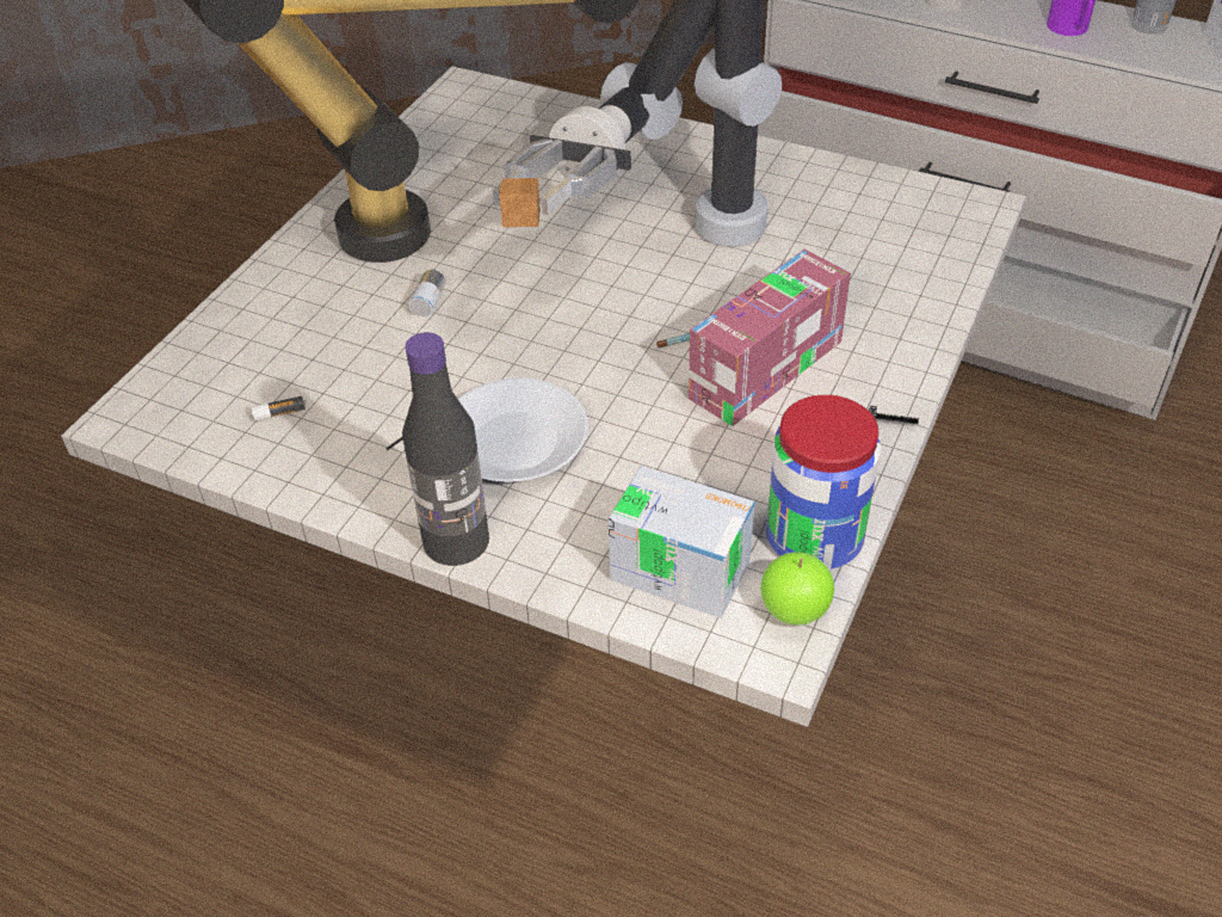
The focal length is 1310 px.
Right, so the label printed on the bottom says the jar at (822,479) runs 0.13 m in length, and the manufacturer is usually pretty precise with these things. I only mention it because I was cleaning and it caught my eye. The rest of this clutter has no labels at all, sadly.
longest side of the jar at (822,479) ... 0.13 m
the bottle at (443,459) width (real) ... 0.055 m
